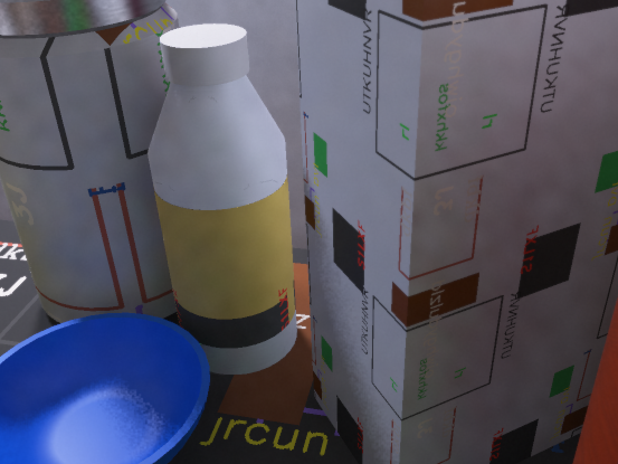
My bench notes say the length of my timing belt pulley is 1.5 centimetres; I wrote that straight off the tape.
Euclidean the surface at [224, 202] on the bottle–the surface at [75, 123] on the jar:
6.5 centimetres
